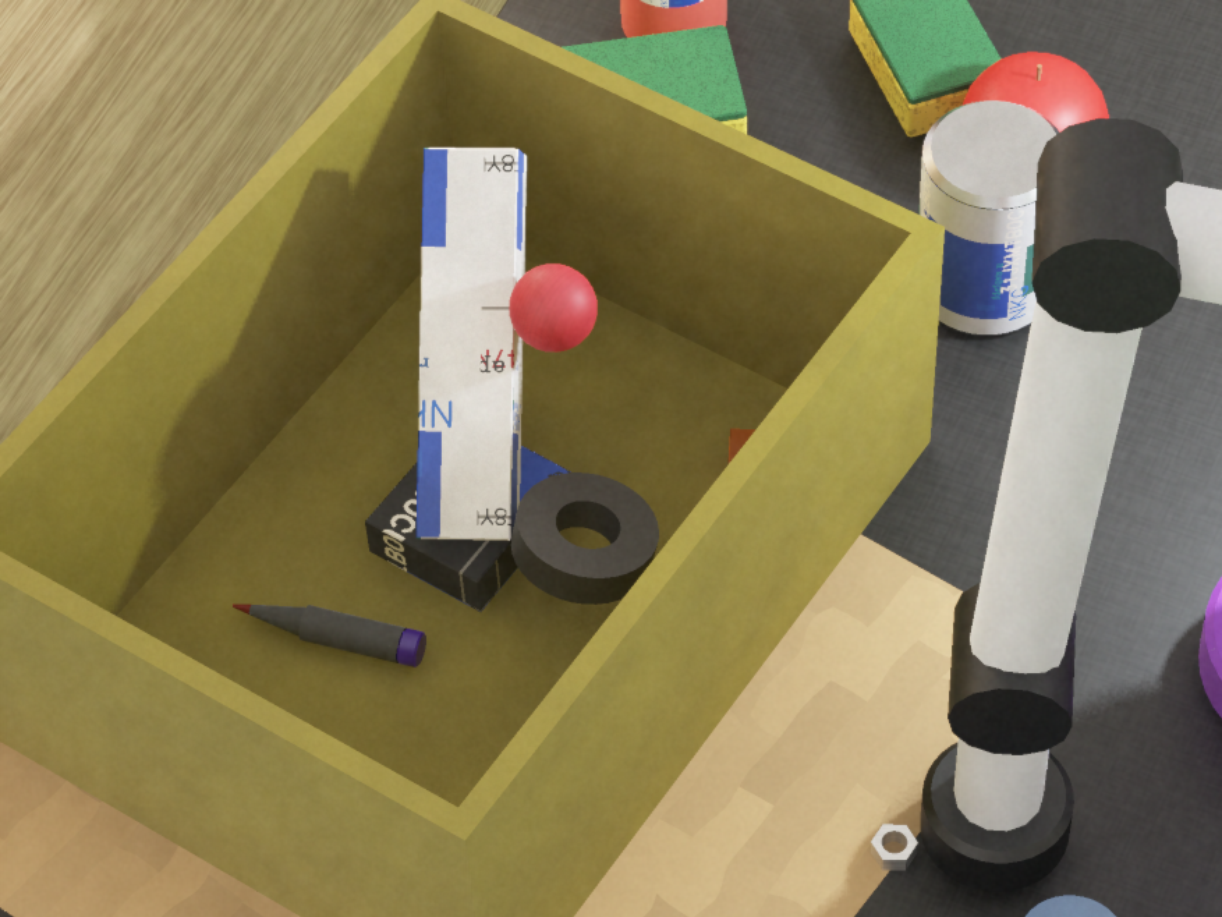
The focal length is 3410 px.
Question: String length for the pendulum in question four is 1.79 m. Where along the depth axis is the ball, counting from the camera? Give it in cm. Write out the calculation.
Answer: Real size: about 4.1 cm
Opposite edges: (522, 277), (583, 338)
Apparent size = sqrt((583 - 522)^2 + (338 - 277)^2) = 86 px
Distance = focal length * real size / apparent size = 3410 * 4.1 / 86 = 162.6 cm
